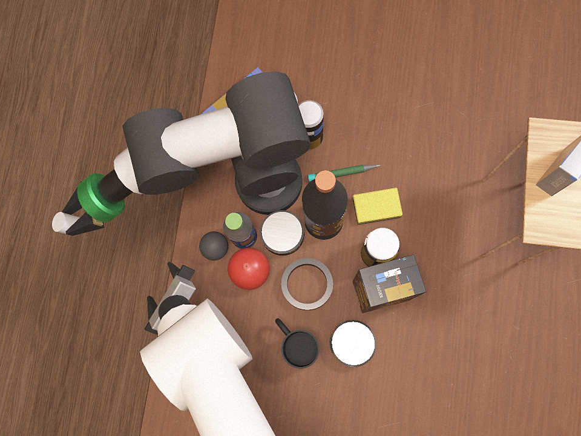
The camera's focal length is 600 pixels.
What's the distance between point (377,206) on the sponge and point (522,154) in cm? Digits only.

30.5

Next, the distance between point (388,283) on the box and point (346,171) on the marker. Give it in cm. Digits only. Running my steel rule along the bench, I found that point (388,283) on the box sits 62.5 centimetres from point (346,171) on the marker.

62.5

